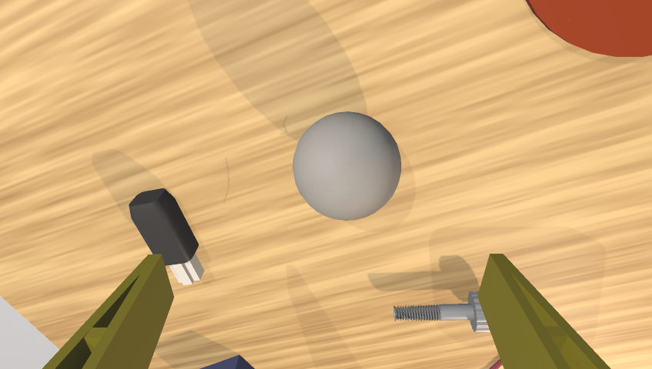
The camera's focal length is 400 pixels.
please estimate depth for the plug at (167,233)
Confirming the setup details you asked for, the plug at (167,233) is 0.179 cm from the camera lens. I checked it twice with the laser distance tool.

It looks closer to 0.179m, so I'd double-check that 0.179 cm.

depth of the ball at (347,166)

0.128m.

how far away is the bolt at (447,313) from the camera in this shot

0.195m.

